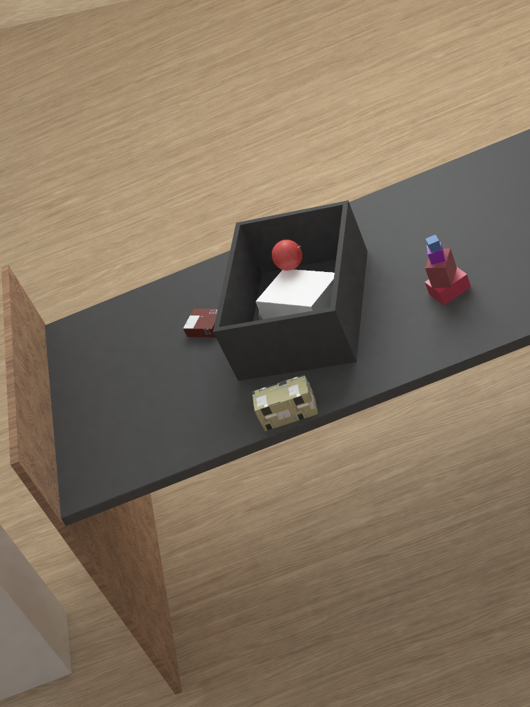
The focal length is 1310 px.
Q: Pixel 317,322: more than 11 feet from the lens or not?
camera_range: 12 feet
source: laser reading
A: Yes.
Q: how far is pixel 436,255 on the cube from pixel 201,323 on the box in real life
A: Approximately 2.6 feet.
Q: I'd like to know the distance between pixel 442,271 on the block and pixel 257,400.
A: Approximately 2.1 feet.
